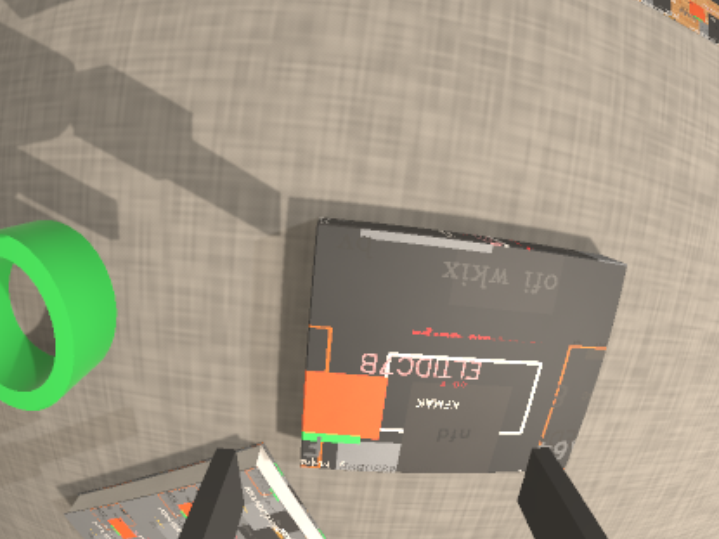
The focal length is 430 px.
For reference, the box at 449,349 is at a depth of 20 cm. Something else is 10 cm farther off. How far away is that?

That comes to 30 cm.

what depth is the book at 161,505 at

Depth: 22 cm.

